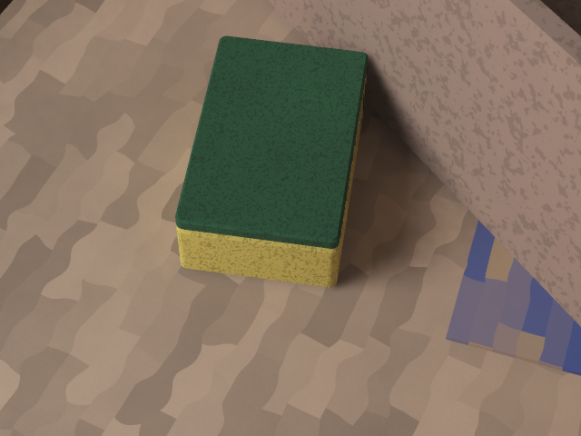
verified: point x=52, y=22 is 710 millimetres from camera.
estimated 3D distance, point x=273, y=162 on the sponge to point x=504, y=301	128 millimetres
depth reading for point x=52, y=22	710 millimetres
